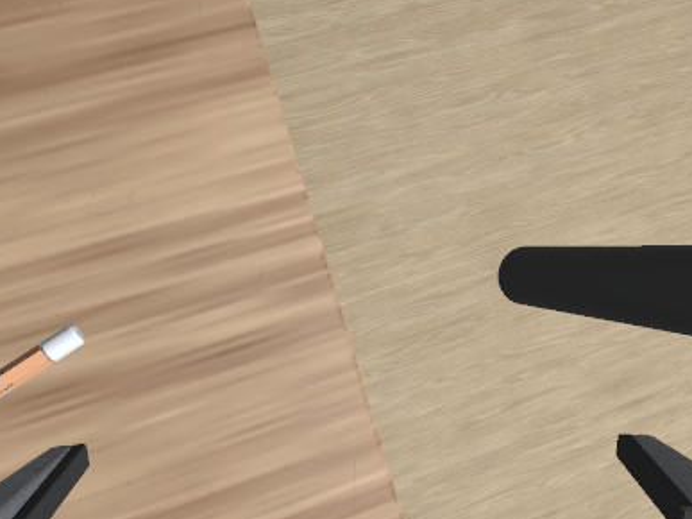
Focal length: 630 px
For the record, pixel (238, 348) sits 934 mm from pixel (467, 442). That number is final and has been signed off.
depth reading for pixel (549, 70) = 1130 mm.
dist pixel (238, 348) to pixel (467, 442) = 934 mm.
